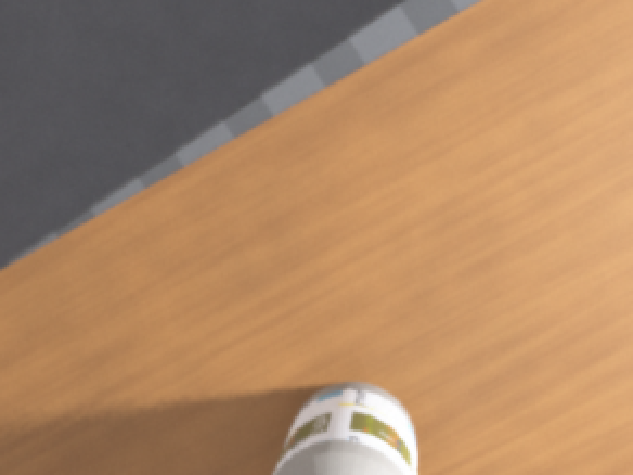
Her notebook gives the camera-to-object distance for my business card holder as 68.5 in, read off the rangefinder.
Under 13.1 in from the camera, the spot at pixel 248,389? no
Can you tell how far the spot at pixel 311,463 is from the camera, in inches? Estimated at 13.2 in.
